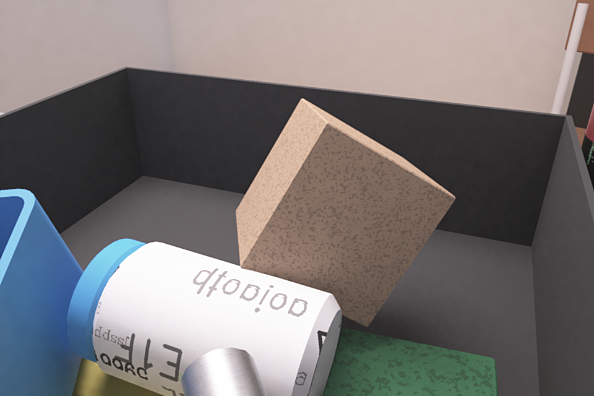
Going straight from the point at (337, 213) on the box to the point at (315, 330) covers 6 cm.
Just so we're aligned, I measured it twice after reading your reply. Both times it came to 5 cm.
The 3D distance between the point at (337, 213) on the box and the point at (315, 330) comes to 5 cm.
